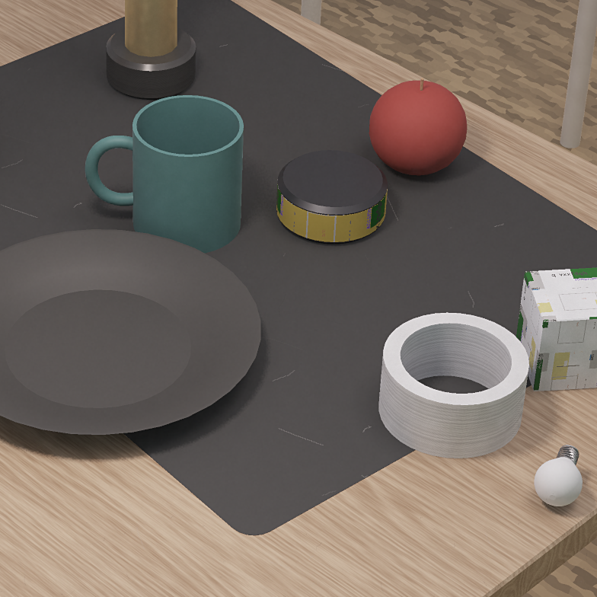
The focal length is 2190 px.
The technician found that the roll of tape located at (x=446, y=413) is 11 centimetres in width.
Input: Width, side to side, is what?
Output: 11 centimetres
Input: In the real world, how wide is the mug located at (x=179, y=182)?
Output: 14 centimetres
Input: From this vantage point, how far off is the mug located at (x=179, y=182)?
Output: That's 186 centimetres.
